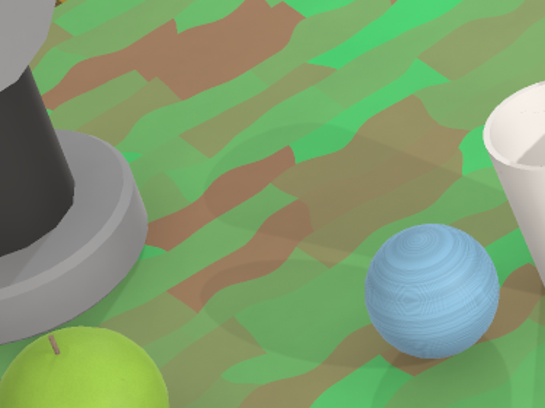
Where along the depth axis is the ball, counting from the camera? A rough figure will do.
The ball sits 117 cm from the camera.

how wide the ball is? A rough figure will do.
The physical width of the ball comes out to 6 cm.

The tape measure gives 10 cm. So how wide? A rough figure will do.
Width-wise, the ball comes in at 10 cm.

